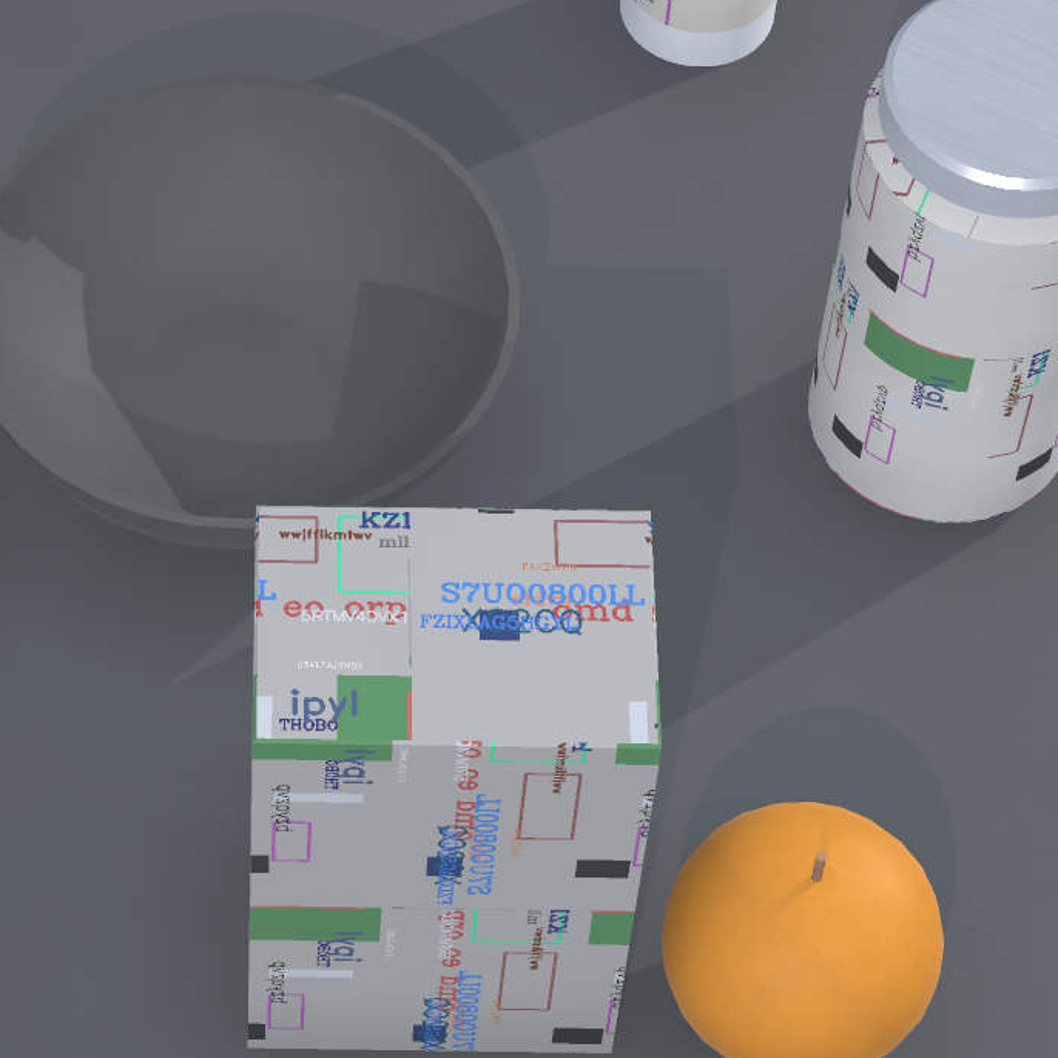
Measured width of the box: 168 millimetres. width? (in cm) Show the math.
Real size ≈ 16.8 cm (your figure)
Answer: 16.8 cm
